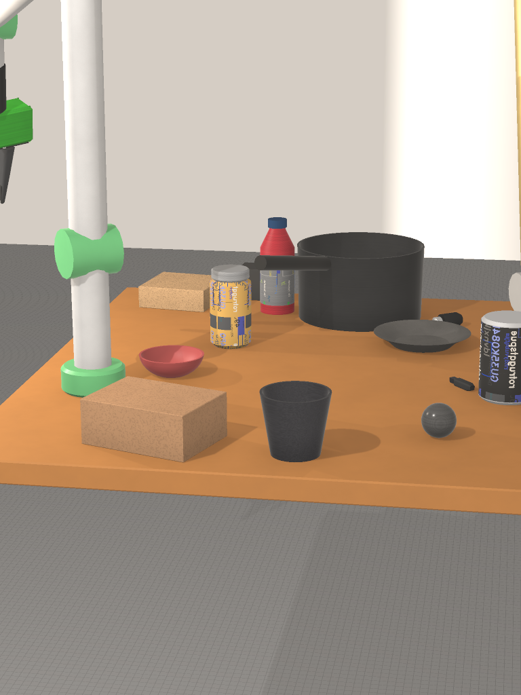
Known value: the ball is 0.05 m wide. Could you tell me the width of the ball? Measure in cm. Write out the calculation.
Real size = 5.0 cm (from the question)
Answer: 5.0 cm
